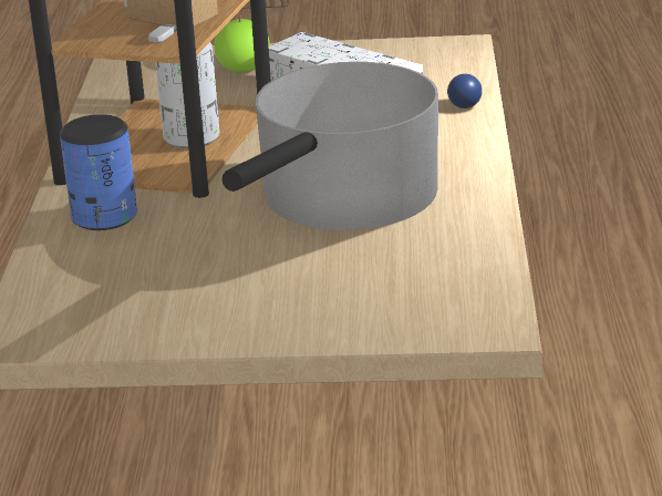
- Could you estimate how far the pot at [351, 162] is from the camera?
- Around 1.72m
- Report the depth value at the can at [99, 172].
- Around 1.76m
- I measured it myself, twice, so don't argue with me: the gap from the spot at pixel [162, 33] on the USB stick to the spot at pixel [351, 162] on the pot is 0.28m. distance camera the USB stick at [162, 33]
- Around 1.84m
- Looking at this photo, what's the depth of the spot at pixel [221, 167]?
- Around 1.93m
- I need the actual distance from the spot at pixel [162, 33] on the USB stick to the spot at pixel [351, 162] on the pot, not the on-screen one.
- 0.28m
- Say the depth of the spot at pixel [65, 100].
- Around 4.2m
